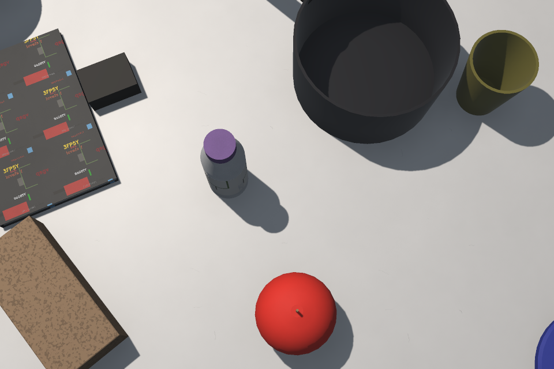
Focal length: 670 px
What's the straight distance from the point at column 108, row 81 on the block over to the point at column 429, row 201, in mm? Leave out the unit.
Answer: 377
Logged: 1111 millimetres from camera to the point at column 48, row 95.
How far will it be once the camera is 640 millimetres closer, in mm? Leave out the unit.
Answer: 471
